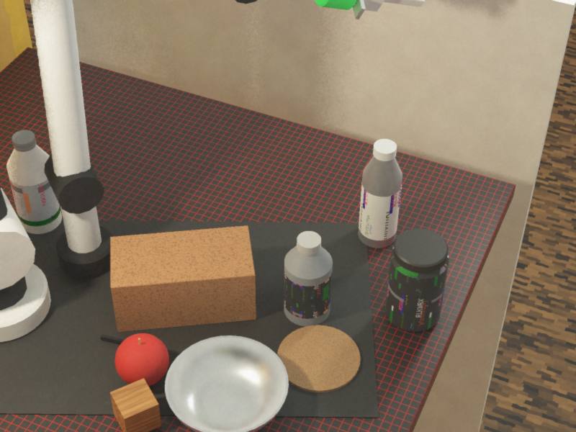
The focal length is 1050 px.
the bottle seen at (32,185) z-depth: 1.42 metres.
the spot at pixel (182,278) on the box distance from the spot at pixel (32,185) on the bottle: 0.27 metres.
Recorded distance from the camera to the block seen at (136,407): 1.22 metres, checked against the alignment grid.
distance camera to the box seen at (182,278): 1.31 metres.
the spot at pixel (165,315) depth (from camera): 1.35 metres.
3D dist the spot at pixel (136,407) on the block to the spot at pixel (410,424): 0.33 metres.
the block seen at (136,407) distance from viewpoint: 1.22 metres.
